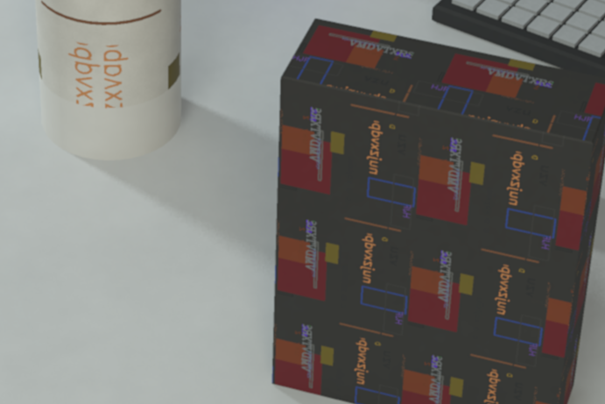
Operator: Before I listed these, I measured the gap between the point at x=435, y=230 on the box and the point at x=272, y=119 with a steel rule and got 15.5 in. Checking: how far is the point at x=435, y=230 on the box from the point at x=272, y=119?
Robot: 15.5 in.
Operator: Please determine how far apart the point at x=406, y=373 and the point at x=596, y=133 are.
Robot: About 9.6 in.
